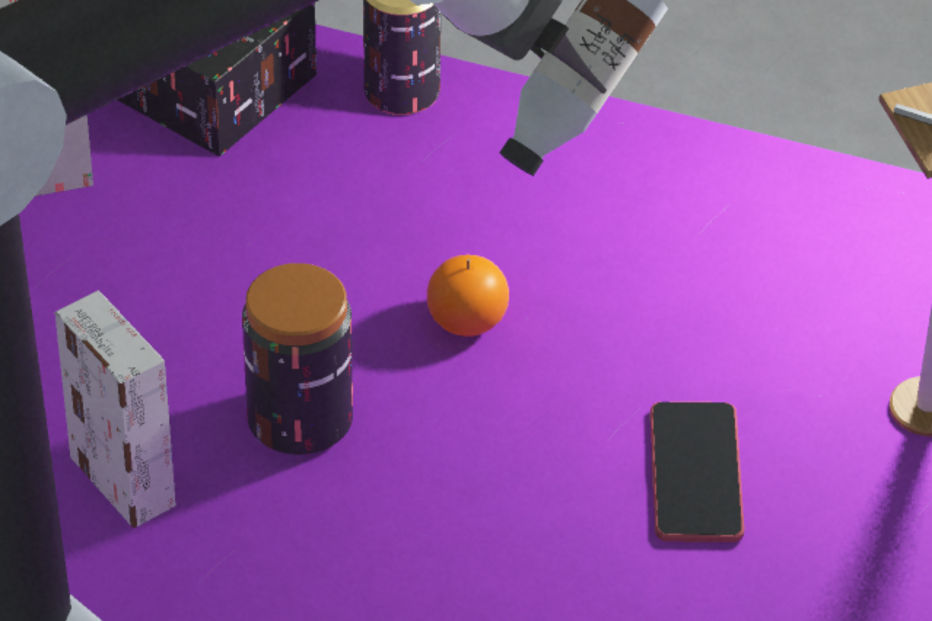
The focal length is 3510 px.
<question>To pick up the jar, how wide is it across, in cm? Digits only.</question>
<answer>8</answer>
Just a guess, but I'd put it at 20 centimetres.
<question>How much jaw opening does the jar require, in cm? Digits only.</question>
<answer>8</answer>
